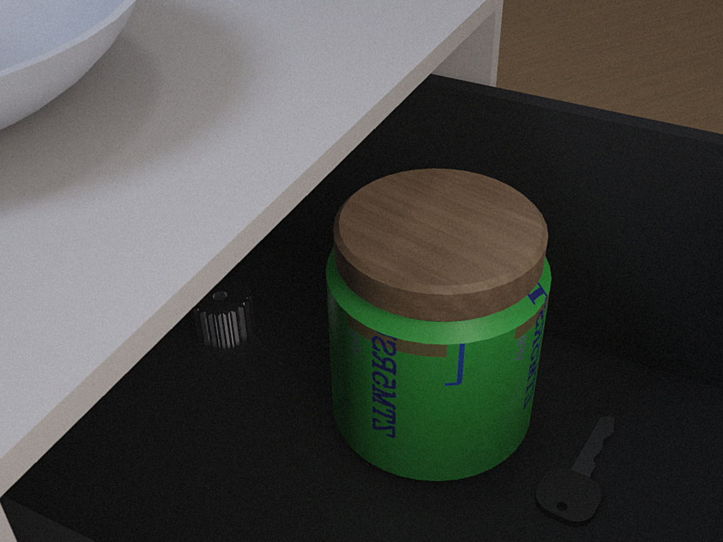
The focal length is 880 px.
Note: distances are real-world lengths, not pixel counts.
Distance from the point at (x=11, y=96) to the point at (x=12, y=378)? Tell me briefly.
Around 7.6 cm.
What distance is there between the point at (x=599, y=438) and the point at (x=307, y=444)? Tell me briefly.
Somewhere around 11.3 cm.
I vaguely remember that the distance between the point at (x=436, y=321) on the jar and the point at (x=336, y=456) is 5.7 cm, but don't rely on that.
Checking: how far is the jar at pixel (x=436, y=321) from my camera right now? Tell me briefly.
Estimated at 27.9 cm.
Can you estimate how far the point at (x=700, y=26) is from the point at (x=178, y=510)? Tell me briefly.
Estimated: 263.1 cm.
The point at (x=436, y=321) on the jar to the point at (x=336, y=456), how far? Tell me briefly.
Straight line: 8.8 cm.
